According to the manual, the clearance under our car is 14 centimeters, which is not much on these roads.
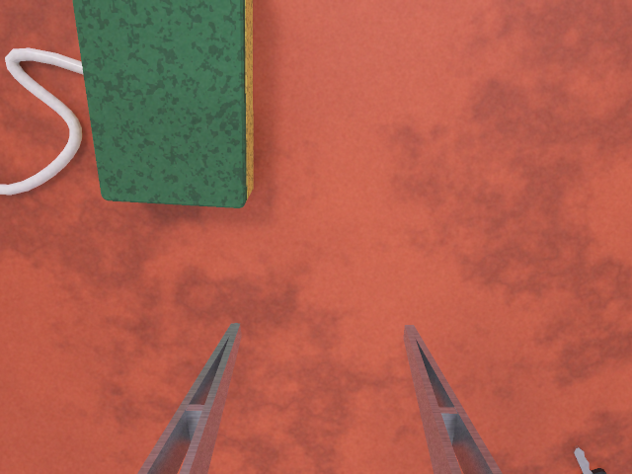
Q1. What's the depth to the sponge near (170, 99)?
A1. 18.8 centimeters

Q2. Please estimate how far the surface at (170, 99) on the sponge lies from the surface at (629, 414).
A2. 33.9 centimeters

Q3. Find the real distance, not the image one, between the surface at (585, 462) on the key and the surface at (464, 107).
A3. 26.5 centimeters

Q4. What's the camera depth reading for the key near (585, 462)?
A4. 30.2 centimeters

